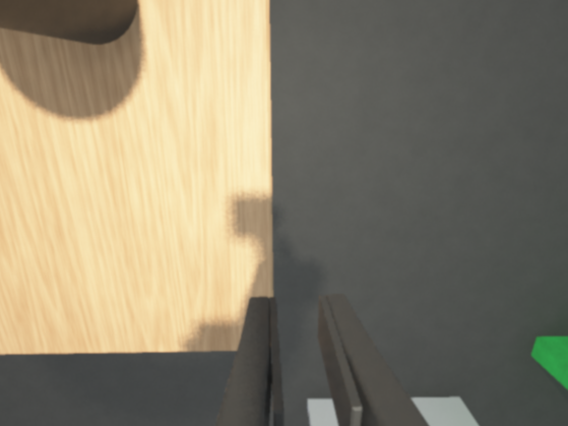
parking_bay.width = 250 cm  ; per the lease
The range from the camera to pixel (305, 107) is 79 cm.
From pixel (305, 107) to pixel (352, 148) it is 17 cm.
